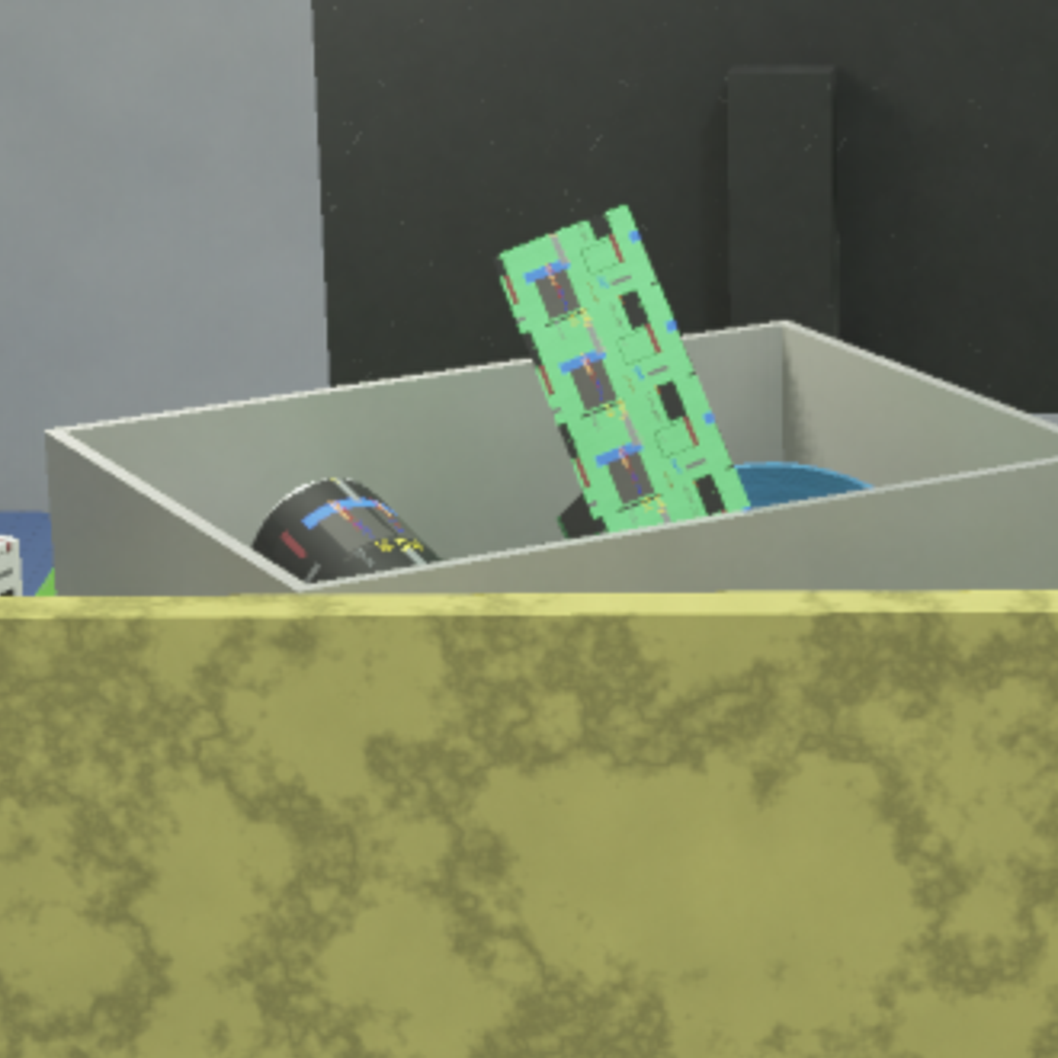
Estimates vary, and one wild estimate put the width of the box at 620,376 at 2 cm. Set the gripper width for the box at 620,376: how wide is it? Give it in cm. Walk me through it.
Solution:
Distance from the camera ≈ 175.0 cm
Opposite edges: (551, 410), (686, 358)
Apparent size = √((686 − 551)² + (410 − 358)²) = 145 px
Focal length ≈ 4010 px
Real size = distance from the camera × apparent size ÷ focal length = 175.0 × 145 ÷ 4010 = 6.3 cm
